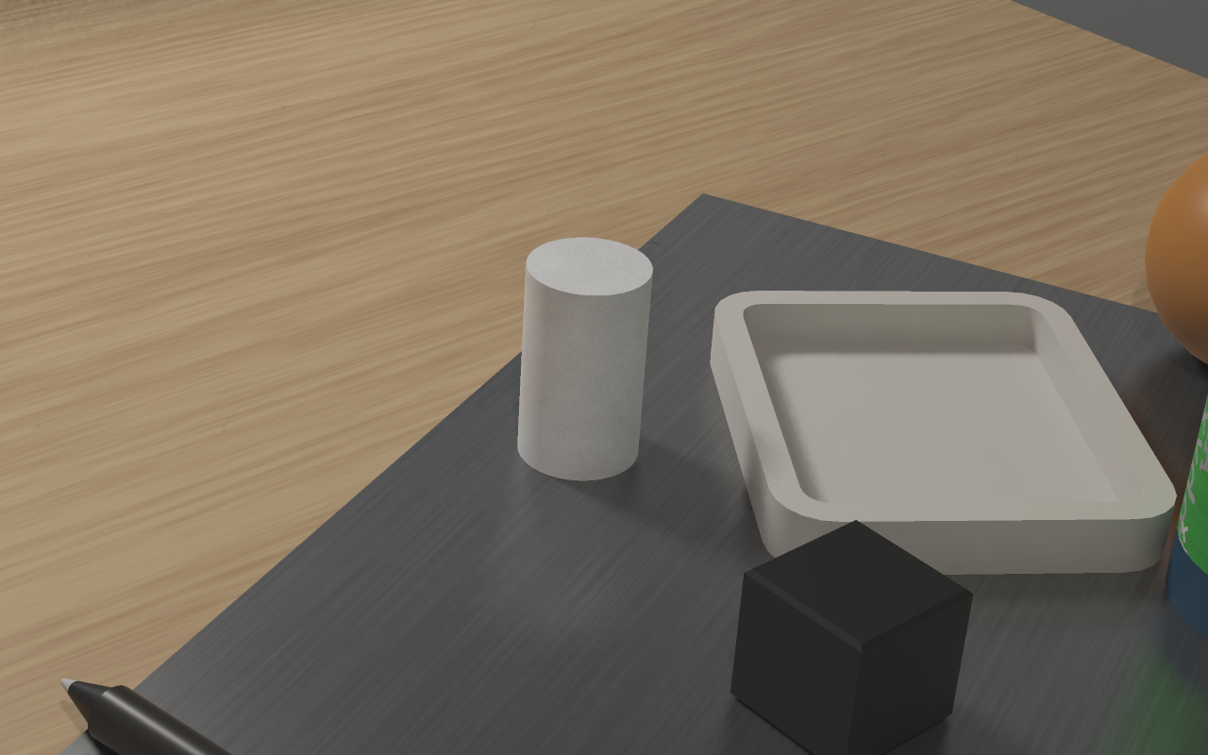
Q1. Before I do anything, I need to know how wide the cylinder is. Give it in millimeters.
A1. 29 mm.

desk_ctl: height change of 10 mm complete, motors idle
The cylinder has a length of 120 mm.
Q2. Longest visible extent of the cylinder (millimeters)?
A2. 120 mm.

